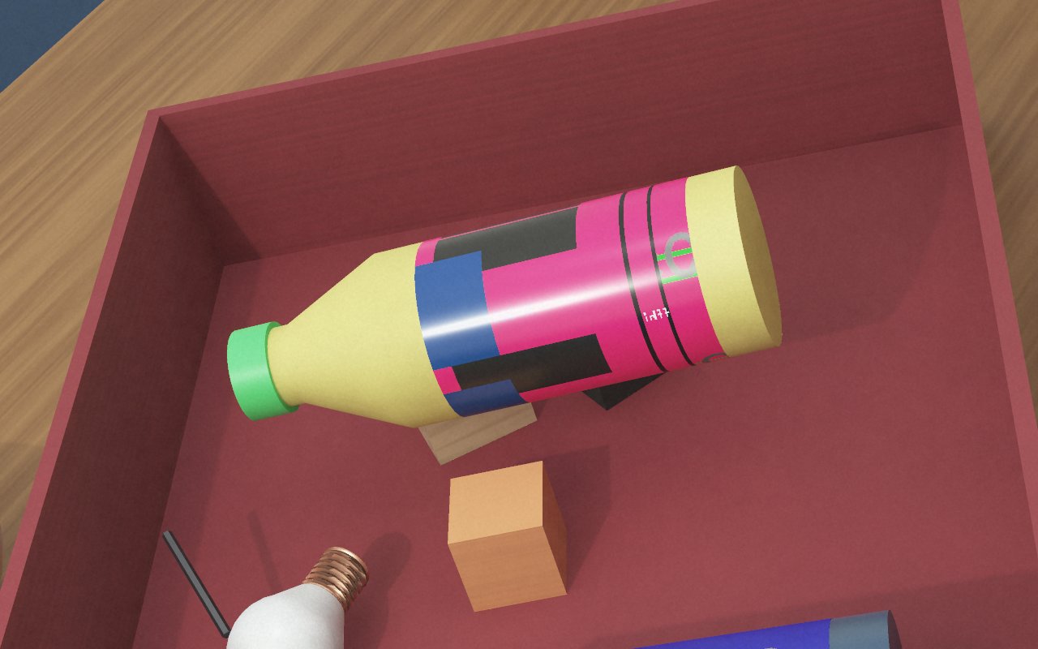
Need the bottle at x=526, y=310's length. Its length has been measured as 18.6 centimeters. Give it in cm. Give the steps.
Actual size = 18.6 cm (as stated)
There's nothing to calculate: the length is 18.6 cm.
